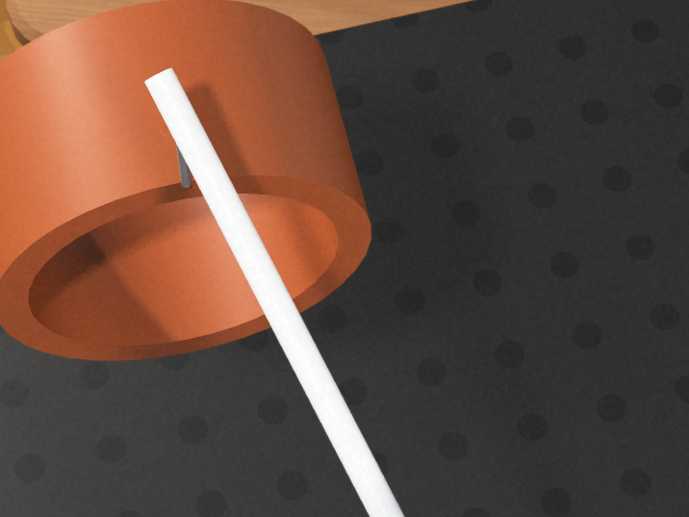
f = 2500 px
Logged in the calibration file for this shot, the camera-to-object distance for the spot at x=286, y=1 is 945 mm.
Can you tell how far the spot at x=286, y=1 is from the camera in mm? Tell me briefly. The camera sees the spot at x=286, y=1 at a depth of 945 mm.
